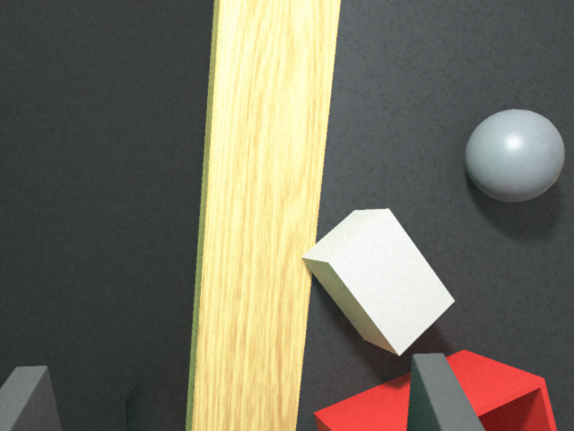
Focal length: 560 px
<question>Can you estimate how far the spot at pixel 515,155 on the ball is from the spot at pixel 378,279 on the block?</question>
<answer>Approx. 12.6 cm.</answer>
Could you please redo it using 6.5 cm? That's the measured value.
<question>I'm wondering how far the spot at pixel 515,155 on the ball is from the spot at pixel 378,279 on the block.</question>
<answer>6.5 cm.</answer>
